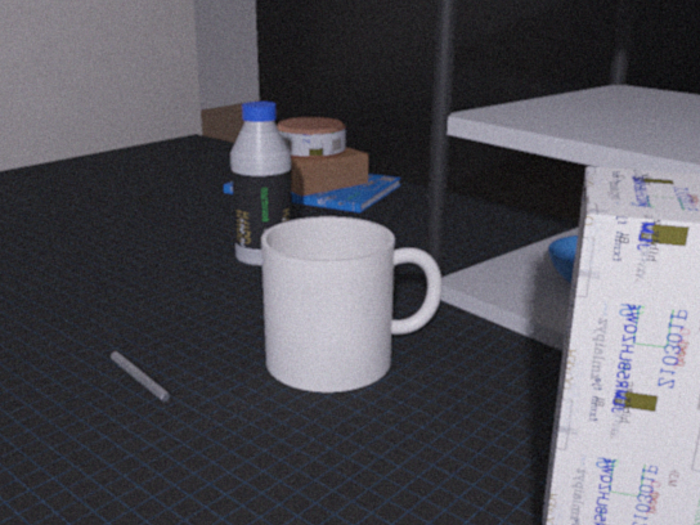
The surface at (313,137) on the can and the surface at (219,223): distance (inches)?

Around 6.2 inches.

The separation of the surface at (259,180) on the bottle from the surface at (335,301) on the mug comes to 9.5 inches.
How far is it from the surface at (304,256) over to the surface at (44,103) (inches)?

26.5 inches

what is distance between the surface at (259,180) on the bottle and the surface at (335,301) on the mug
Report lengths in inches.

Straight line: 9.5 inches.

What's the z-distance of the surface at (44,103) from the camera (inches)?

It's 41.9 inches away.

